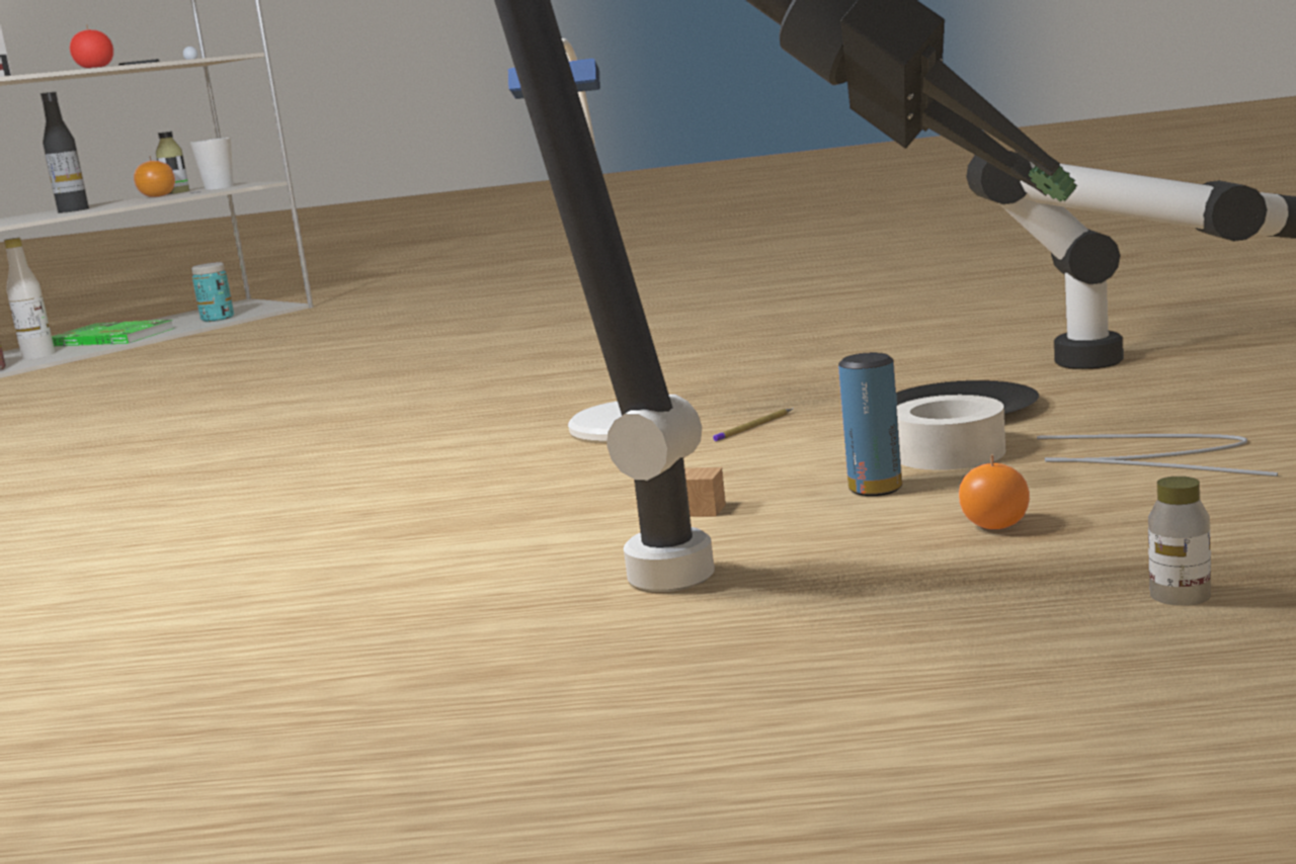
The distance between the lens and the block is 137.5cm.
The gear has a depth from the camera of 96.7cm.
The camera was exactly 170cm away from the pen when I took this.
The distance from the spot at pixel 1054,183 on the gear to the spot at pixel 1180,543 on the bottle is 29cm.
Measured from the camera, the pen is 170cm away.
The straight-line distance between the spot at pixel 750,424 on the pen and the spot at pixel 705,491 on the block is 32cm.
